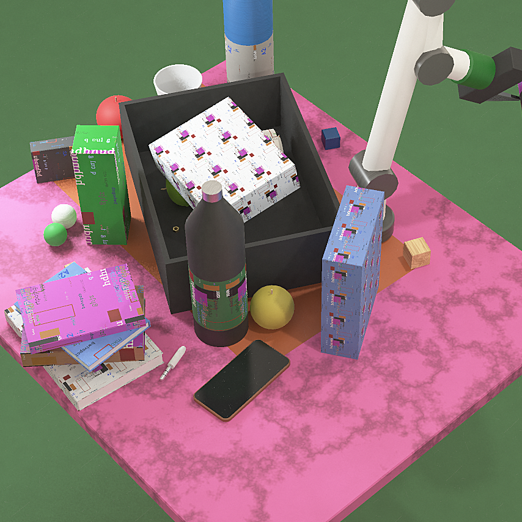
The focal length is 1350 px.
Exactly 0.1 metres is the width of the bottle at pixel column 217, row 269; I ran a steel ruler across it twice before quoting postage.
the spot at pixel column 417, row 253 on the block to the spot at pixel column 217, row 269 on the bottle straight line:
0.46 metres.
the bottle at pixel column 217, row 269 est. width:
0.1 metres.
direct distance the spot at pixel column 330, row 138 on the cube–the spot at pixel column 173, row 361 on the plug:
0.66 metres.
